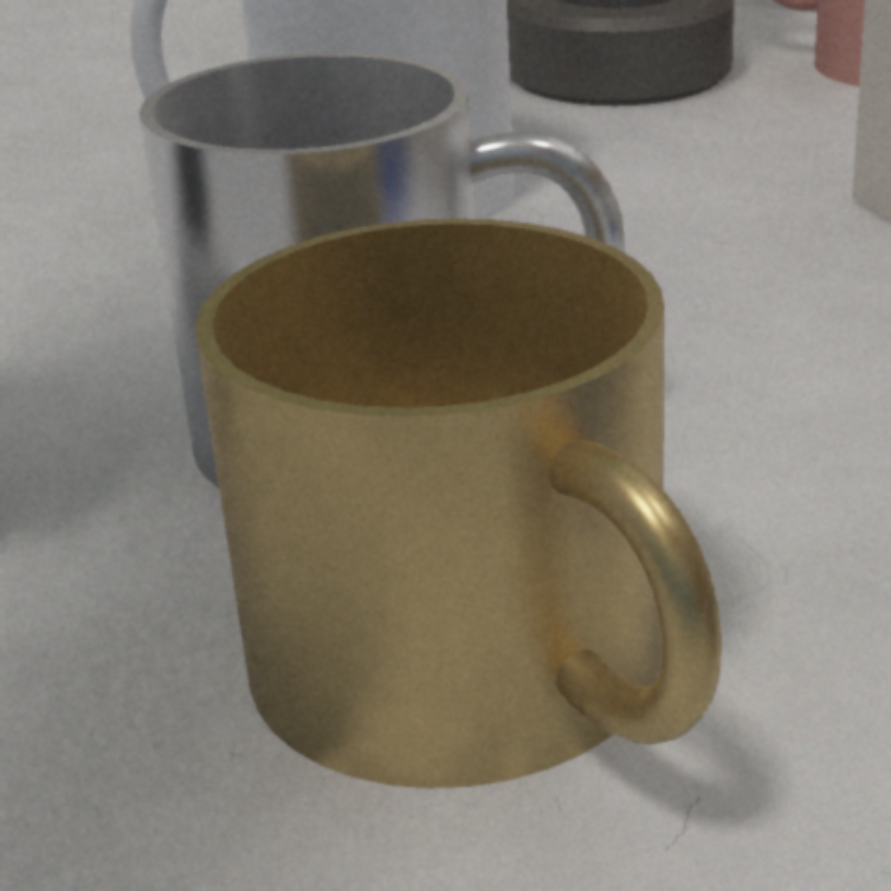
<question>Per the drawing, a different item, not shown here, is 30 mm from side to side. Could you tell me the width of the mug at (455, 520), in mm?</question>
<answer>roughly 81 mm</answer>
